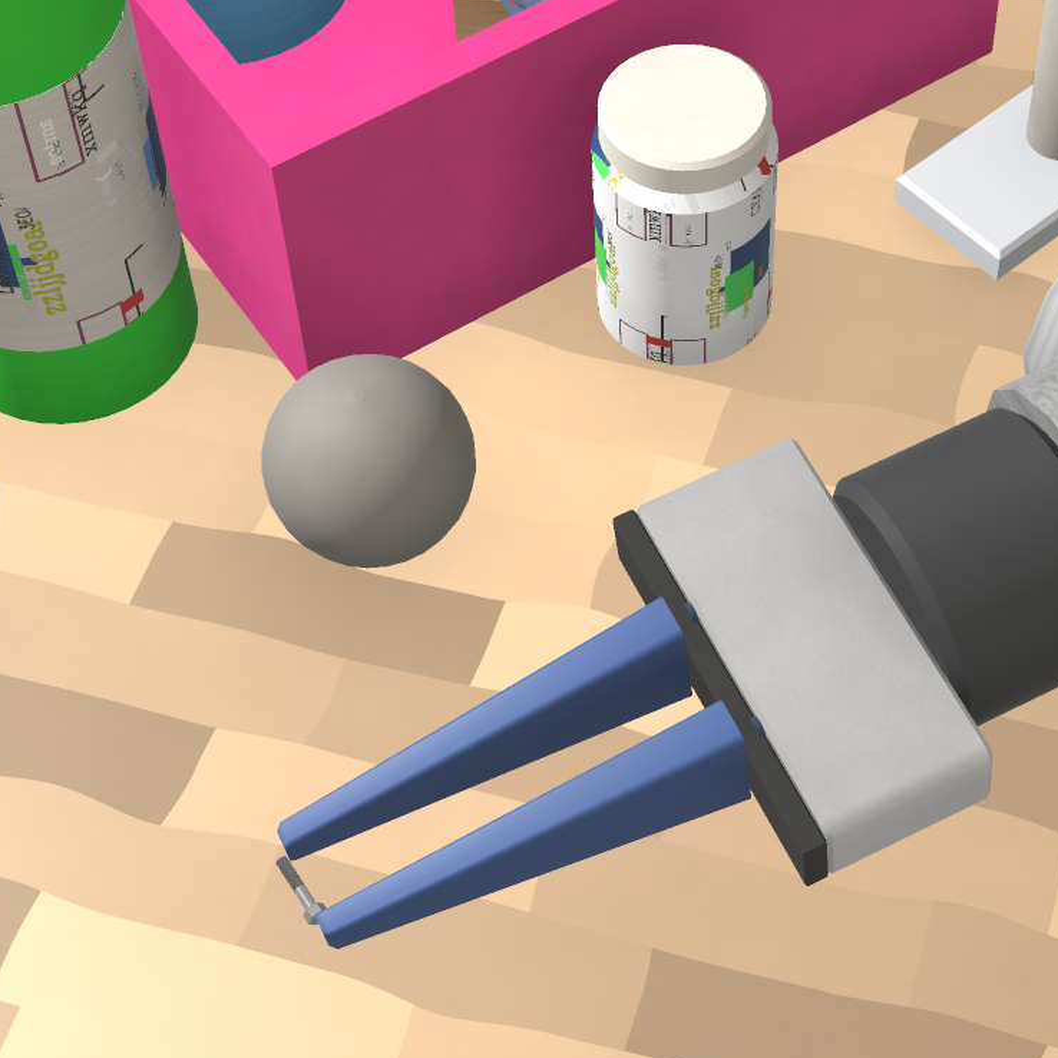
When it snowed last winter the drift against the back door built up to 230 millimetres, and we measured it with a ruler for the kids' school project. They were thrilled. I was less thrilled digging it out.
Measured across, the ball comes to 68 millimetres.
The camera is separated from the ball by 841 millimetres.
